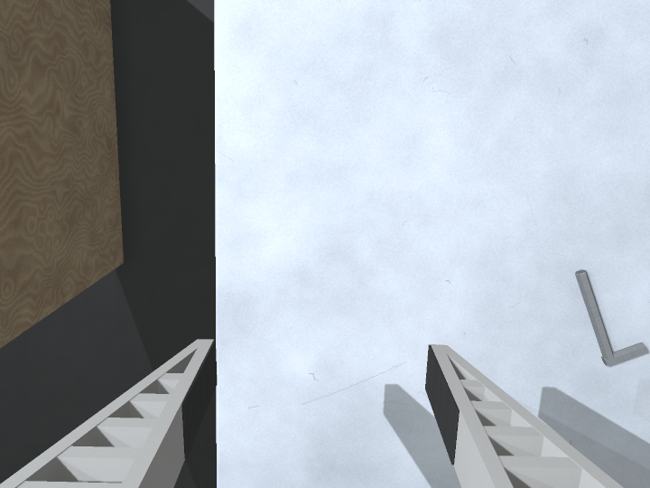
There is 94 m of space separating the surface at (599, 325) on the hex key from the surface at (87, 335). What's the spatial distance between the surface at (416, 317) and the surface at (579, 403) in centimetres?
9 cm

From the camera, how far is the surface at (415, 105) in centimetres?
22 cm

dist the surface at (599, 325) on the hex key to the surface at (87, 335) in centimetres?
It looks closer to 94 cm, so I'd double-check that 94 m.

